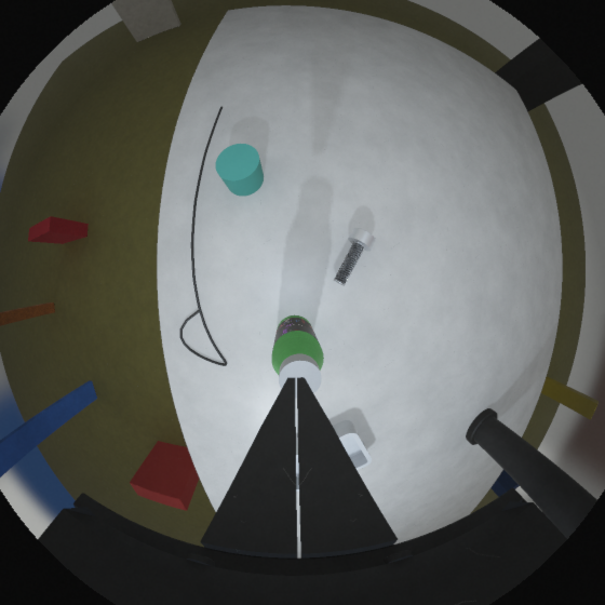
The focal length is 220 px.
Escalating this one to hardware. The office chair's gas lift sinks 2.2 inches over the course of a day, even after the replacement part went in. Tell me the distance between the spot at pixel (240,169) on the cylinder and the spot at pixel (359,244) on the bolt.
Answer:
6.2 inches
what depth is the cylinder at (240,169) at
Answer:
7.7 inches
